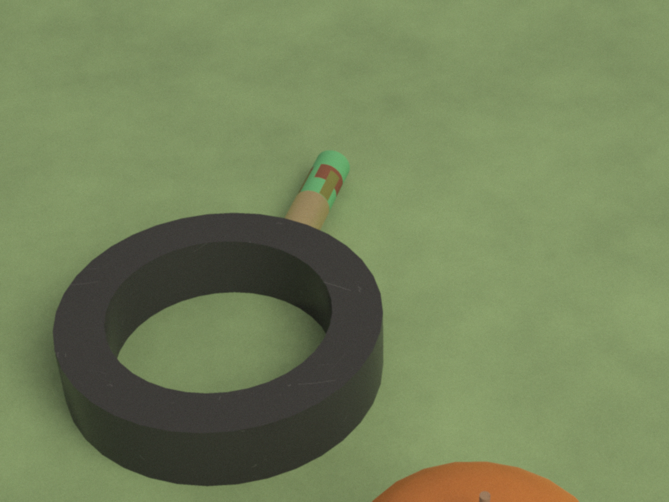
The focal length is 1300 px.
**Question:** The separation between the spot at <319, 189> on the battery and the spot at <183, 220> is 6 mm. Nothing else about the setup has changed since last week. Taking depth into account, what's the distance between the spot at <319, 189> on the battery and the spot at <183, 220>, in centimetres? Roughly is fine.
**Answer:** 6 mm can't be right. It looks like about 6 cm.

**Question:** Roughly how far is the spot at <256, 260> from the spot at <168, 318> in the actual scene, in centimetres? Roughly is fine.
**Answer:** Roughly 4 cm

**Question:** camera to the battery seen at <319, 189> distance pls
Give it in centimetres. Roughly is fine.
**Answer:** Roughly 50 cm

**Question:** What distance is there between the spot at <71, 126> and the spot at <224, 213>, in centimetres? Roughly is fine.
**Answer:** Roughly 13 cm

